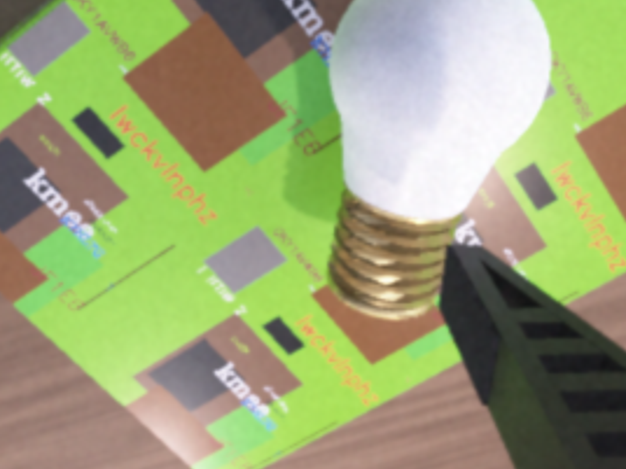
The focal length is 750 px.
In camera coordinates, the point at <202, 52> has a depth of 6.5 inches.
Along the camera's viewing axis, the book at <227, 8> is 6.3 inches out.
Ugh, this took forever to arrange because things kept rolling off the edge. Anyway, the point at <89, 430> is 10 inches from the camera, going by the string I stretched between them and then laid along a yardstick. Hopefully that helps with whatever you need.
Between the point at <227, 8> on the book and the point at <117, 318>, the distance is 3.5 inches.
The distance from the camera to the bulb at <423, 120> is 5.3 inches.
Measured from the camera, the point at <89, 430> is 10 inches away.
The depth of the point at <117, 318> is 7.9 inches.
